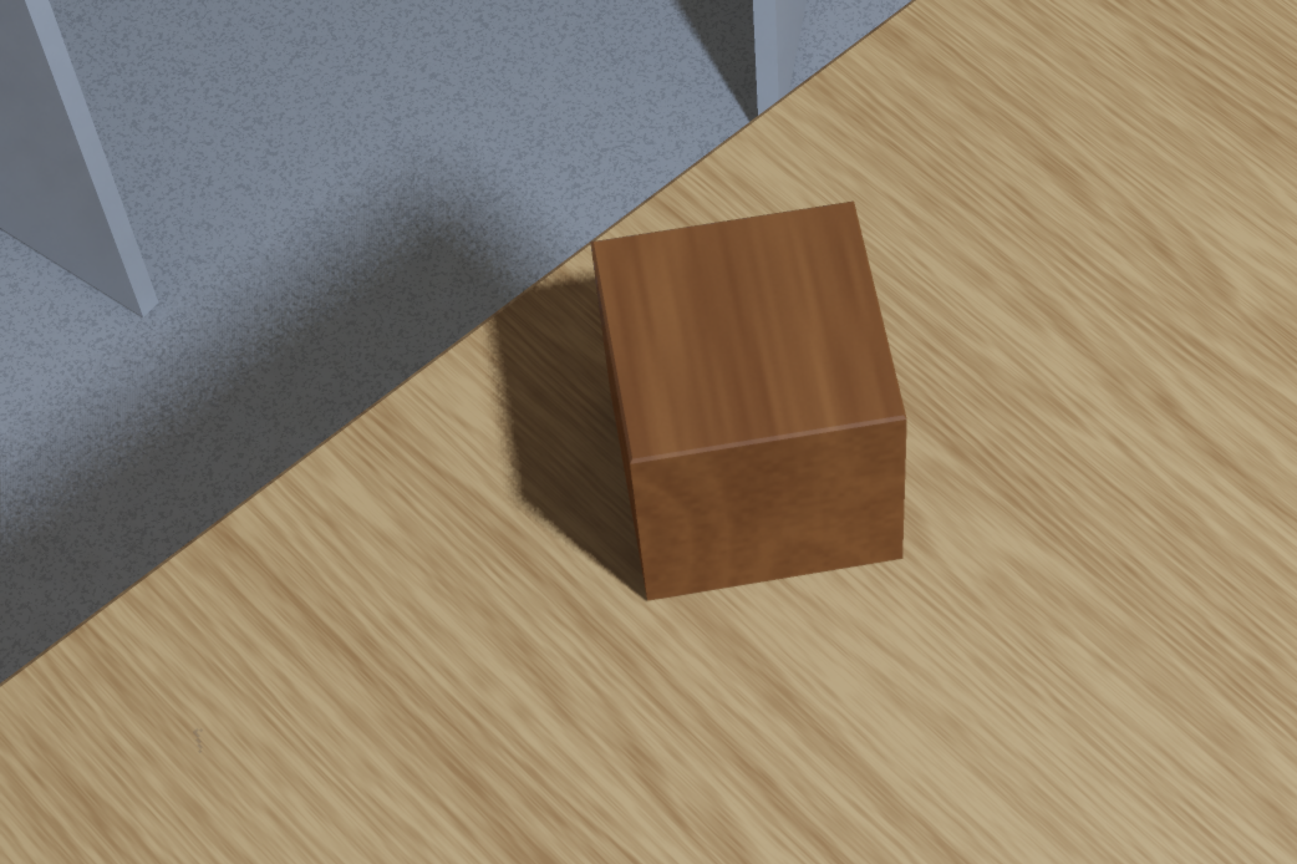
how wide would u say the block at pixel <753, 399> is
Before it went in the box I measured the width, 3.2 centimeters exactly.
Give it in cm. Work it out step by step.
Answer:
Actual size = 3.2 cm, as given
There's nothing to calculate: the width is 3.2 cm.
